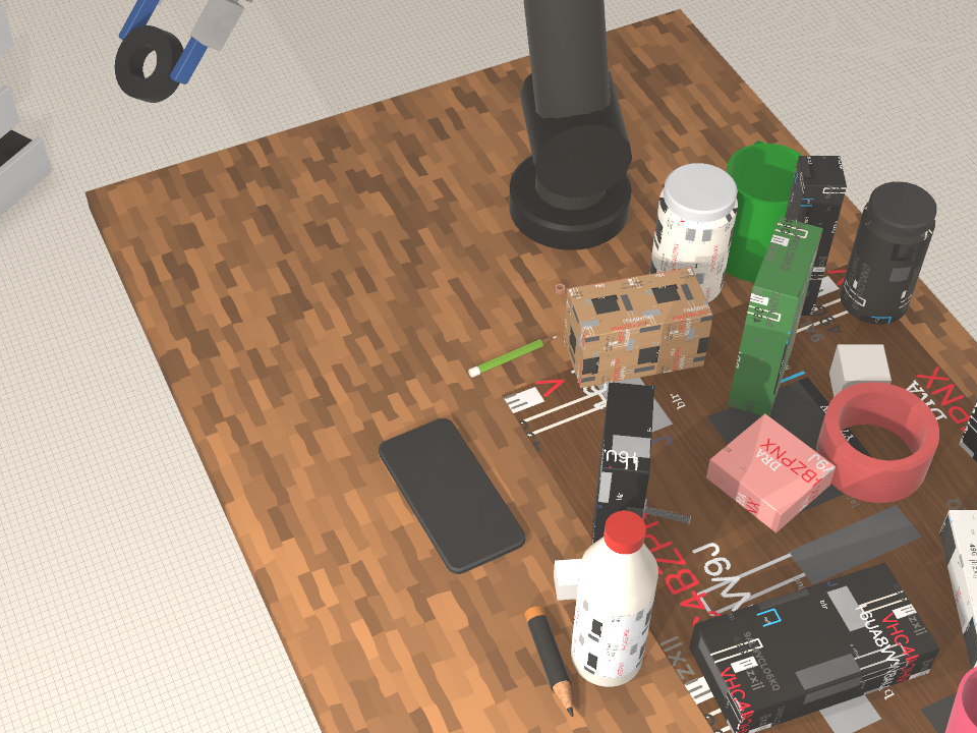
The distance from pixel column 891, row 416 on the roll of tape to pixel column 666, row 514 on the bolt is 23.6 centimeters.
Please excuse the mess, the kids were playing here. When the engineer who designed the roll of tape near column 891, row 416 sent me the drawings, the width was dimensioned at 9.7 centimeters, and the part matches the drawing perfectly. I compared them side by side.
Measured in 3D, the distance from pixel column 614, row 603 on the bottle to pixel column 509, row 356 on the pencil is 37.1 centimeters.
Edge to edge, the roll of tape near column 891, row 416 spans 9.7 centimeters.
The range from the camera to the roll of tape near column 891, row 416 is 141.5 centimeters.
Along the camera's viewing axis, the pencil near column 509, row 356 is 147.9 centimeters out.
